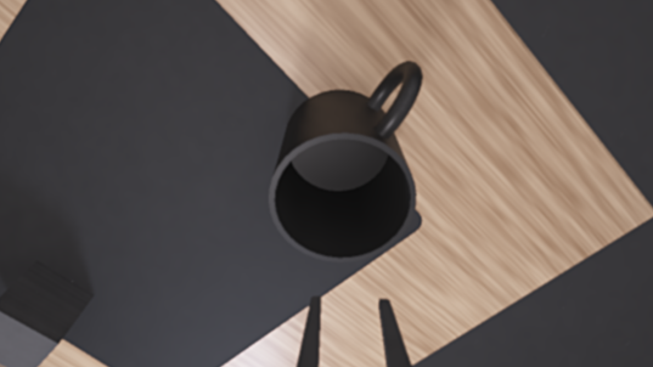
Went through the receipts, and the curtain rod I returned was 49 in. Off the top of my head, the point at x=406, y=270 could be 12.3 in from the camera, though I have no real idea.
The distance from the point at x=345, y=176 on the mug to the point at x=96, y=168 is 7.3 in.
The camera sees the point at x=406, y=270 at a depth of 13.6 in.
